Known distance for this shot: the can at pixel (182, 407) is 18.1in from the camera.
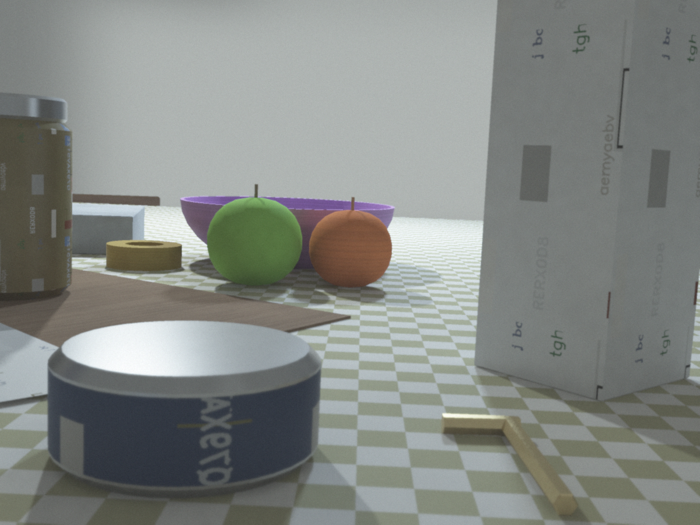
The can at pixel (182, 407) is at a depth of 18.1in.
